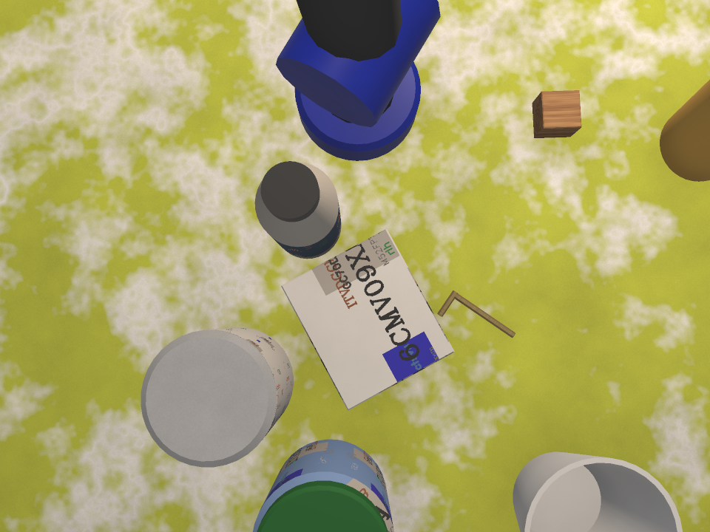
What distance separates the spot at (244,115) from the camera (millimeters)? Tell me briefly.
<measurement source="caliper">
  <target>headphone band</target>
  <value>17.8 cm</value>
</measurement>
The camera is 493 millimeters from the spot at (244,115).

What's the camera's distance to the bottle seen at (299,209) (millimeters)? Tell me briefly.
It's 353 millimeters away.

